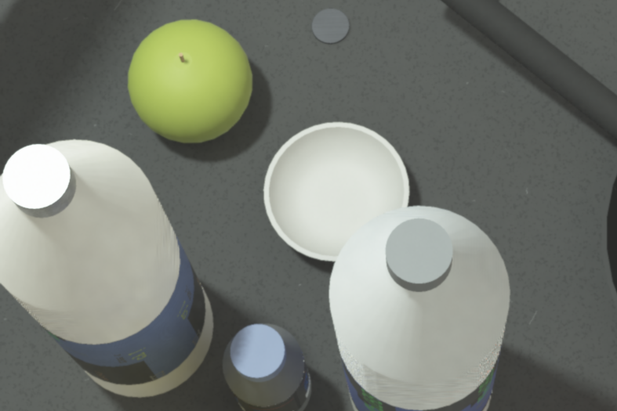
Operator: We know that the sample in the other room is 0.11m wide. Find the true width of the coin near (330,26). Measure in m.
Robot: around 0.025m
